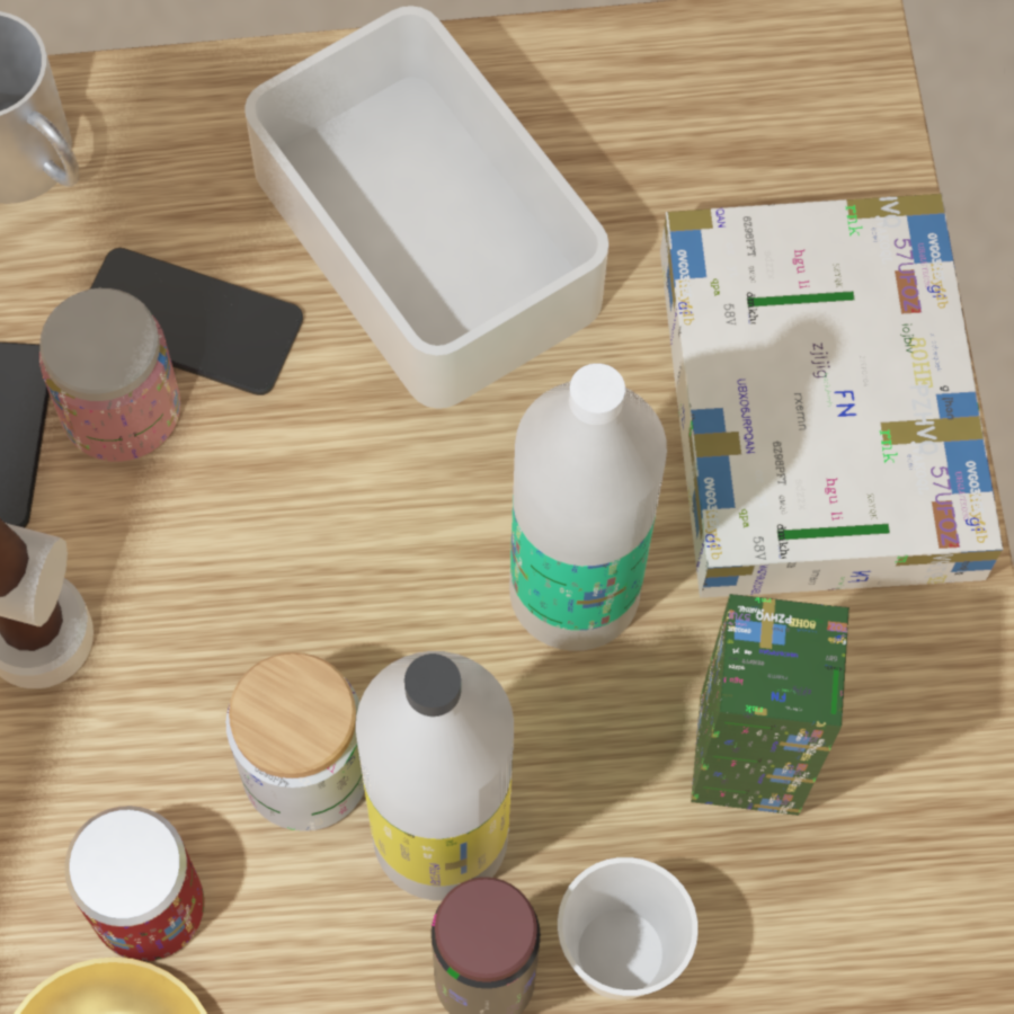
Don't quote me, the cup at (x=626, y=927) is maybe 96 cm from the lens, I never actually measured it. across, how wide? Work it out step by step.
Depth ≈ 141.4 cm
Edge pixels: (564, 951), (691, 901)
Span in pixels = √((691 − 564)² + (951 − 901)²) = 136 px
Focal length ≈ 2310 px
True span = depth × span in pixels / focal length = 141.4 × 136 / 2310 = 8.3 cm
